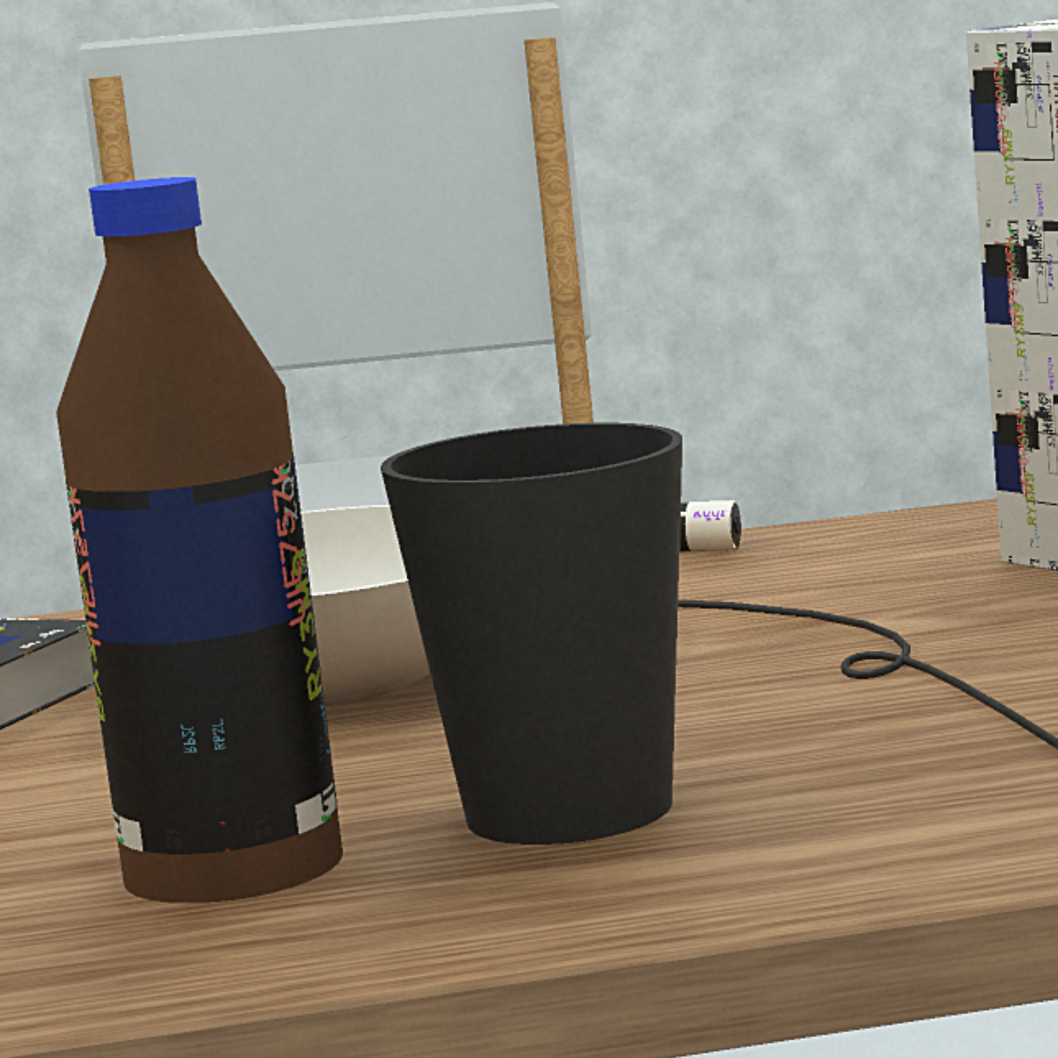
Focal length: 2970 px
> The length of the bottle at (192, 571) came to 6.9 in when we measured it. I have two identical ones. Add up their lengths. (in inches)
13.8 in
